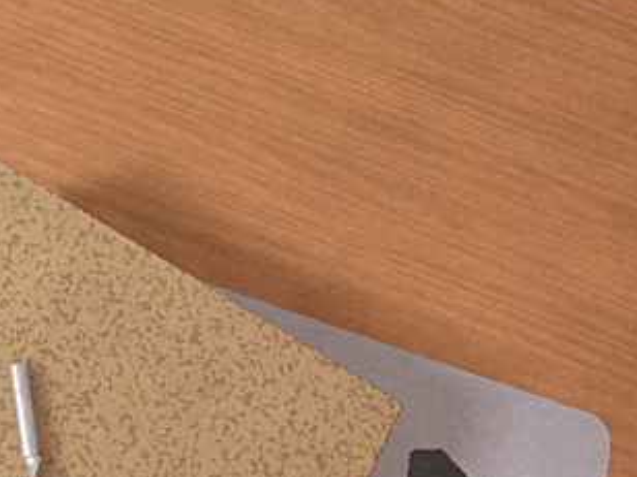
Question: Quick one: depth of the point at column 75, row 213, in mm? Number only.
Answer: 281

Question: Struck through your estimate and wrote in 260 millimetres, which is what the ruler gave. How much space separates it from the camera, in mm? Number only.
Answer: 260

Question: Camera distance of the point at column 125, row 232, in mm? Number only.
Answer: 325

